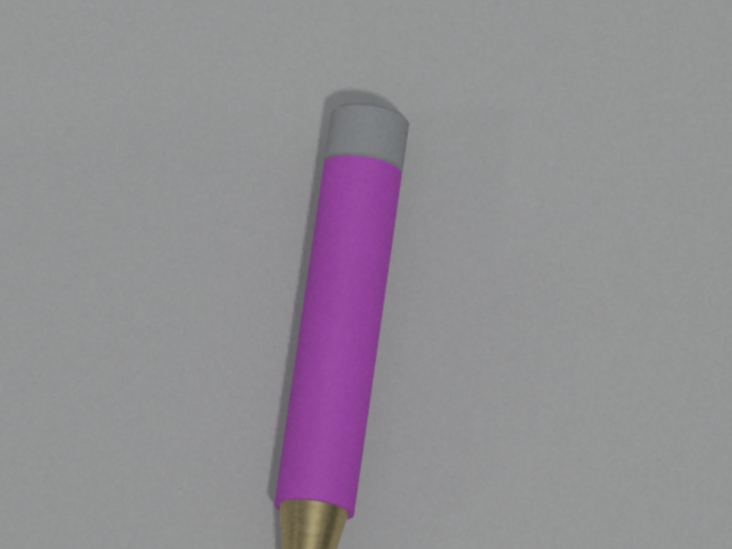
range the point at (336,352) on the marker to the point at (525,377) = 48 mm.
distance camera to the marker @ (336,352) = 1128 mm.
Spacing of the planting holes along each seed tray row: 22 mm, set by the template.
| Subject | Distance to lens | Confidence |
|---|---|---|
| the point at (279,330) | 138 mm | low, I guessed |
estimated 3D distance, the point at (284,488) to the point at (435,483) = 38 mm.
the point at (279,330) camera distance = 1149 mm.
